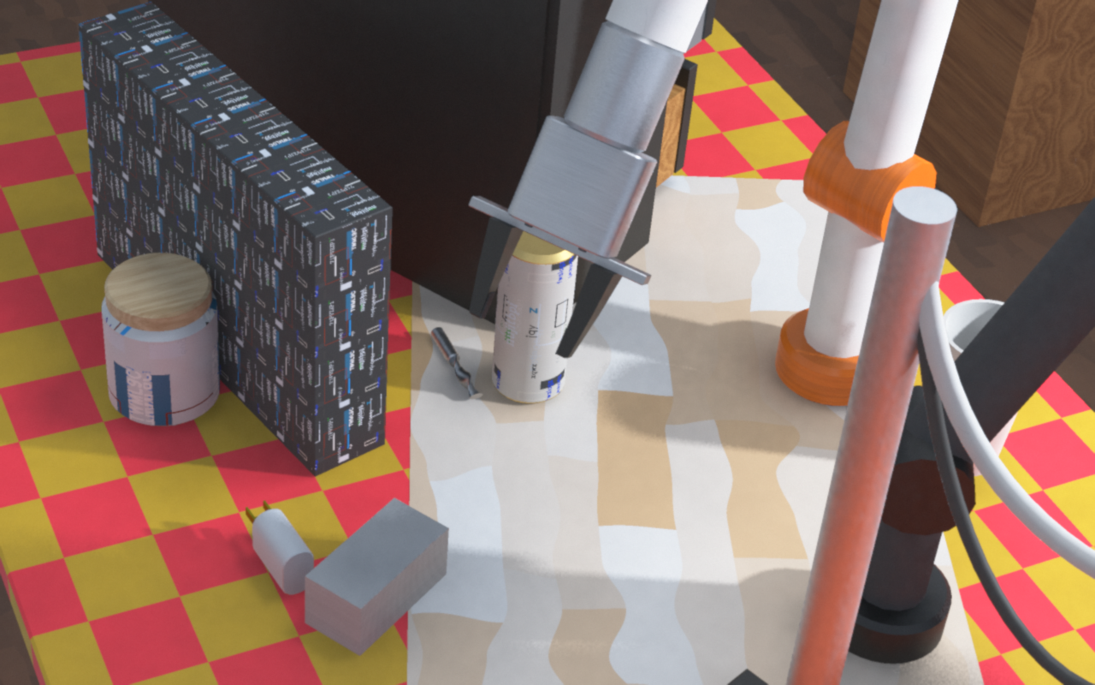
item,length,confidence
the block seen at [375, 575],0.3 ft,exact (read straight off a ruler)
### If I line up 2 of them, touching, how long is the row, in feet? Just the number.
0.6

